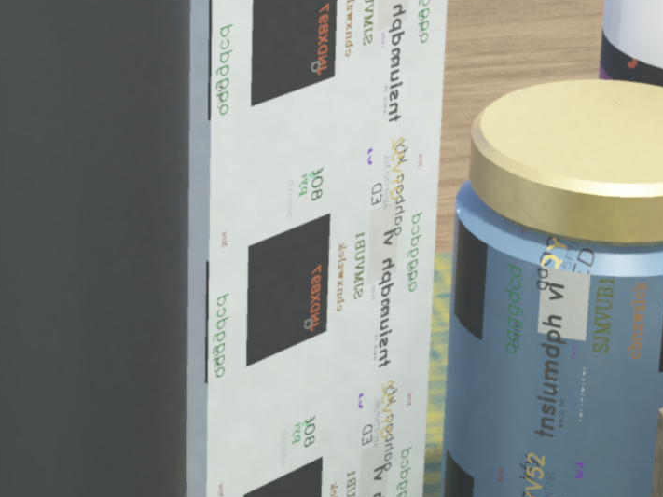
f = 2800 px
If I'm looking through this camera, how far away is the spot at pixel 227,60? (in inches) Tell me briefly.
Looks like 21.4 in.
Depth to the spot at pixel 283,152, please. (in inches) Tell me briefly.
Looks like 22.2 in.
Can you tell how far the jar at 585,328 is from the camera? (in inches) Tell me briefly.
The camera is 24.4 in from the jar at 585,328.
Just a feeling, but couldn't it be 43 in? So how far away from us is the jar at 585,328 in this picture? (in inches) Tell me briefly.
The camera is 24.4 in from the jar at 585,328.
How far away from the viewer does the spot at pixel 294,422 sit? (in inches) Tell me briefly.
Roughly 23.5 in.
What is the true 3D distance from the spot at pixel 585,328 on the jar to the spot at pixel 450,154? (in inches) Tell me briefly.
About 92.4 in, straight-line.
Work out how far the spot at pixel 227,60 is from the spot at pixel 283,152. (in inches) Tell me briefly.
About 1.1 in.
